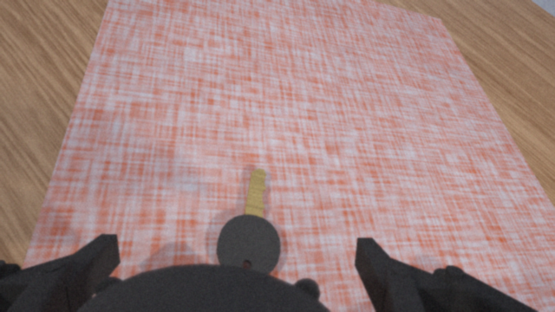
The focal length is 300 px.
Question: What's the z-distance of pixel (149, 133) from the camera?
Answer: The distance from the camera to pixel (149, 133) is 14.3 cm.

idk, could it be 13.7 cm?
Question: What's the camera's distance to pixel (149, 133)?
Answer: Pixel (149, 133) has a depth from the camera of 14.3 cm.

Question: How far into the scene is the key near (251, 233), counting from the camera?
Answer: Relative to the camera, the key near (251, 233) sits at a depth of 12.9 cm.

